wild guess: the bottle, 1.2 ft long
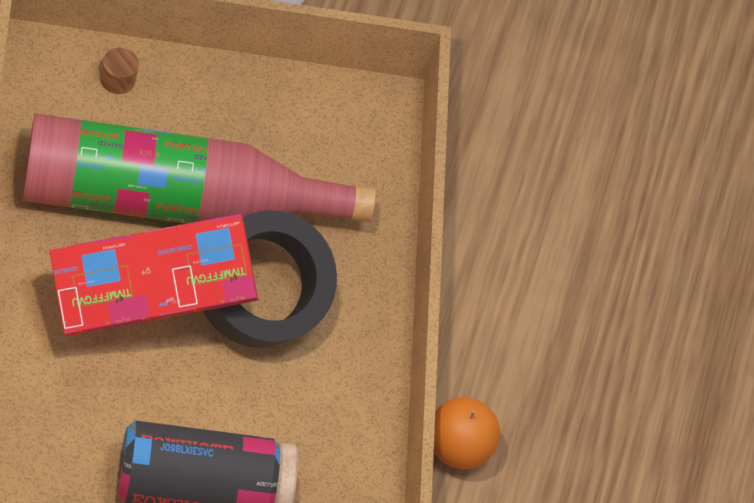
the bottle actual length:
1 ft
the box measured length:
0.5 ft
